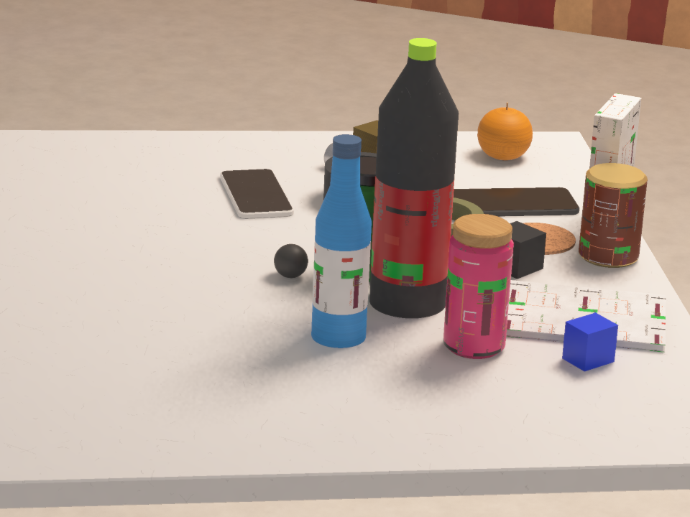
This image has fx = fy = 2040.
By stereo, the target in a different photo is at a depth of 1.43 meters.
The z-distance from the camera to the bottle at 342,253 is 2.17 meters.
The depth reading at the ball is 2.35 meters.
